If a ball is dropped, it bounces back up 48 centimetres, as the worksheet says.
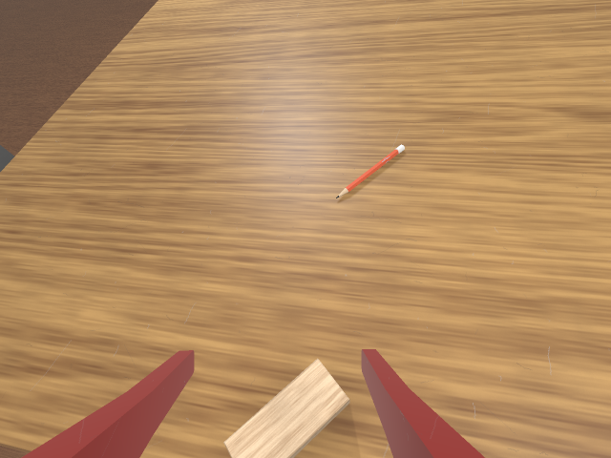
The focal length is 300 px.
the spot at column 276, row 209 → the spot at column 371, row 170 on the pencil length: 13.5 centimetres
